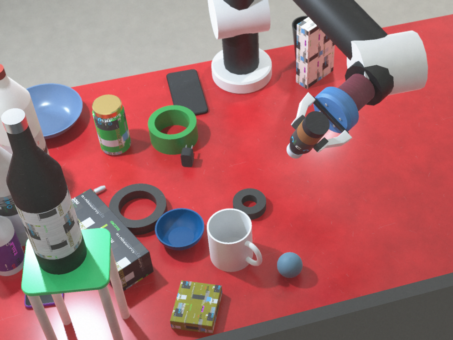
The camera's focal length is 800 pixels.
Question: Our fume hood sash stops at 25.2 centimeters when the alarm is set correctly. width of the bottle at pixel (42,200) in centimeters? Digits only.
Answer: 7.5

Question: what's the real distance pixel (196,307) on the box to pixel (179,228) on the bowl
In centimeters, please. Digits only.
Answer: 20.3

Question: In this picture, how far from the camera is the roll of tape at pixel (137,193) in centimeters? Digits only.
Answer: 164.1

